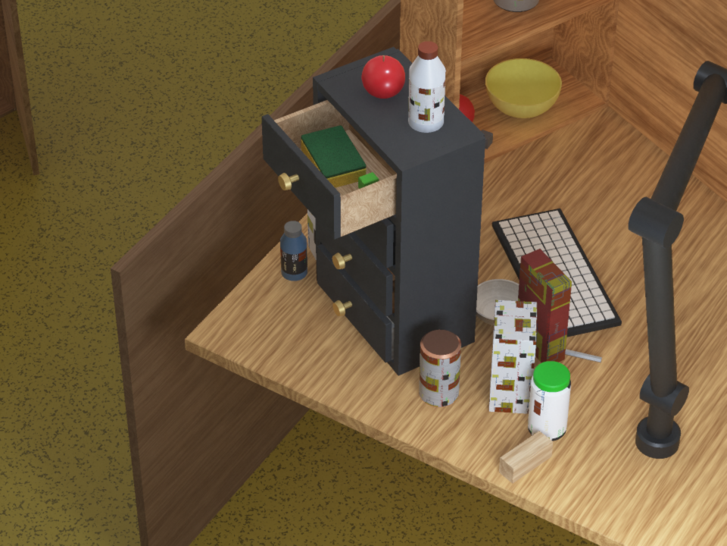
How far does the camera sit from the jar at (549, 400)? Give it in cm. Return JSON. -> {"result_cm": 342}
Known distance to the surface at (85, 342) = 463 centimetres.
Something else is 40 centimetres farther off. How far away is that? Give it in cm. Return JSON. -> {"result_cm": 503}
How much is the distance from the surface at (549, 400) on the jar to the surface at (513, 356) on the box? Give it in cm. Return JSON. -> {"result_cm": 9}
